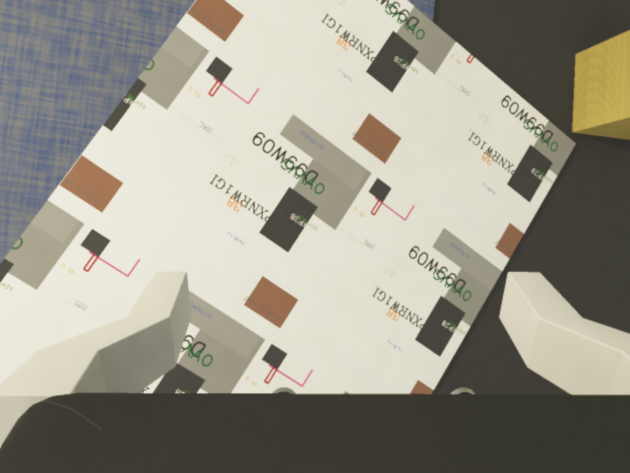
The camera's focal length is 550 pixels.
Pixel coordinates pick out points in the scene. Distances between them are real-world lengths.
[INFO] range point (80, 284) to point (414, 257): 16.4 centimeters
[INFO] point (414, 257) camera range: 29 centimeters
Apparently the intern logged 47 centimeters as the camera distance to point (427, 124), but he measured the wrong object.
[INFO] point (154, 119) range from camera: 25.4 centimeters
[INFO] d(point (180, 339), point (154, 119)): 13.5 centimeters
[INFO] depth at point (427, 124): 29.3 centimeters
